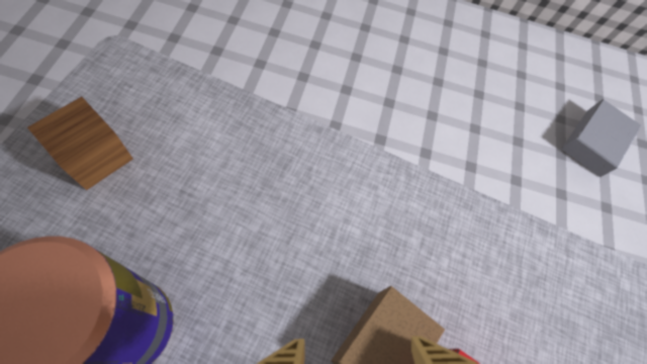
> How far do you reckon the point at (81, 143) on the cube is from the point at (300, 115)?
approx. 182 mm
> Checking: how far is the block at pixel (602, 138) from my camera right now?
approx. 371 mm
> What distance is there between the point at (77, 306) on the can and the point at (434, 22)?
approx. 435 mm
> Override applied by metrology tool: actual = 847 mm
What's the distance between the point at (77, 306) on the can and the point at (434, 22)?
847 mm
